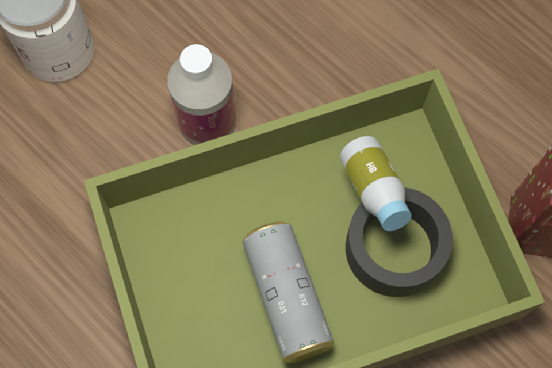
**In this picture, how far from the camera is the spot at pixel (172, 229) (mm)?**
Looks like 911 mm.

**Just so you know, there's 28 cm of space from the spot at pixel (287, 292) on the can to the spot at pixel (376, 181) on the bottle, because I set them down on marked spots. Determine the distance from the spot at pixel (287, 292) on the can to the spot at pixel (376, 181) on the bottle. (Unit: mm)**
No need to estimate: it's 280 mm.

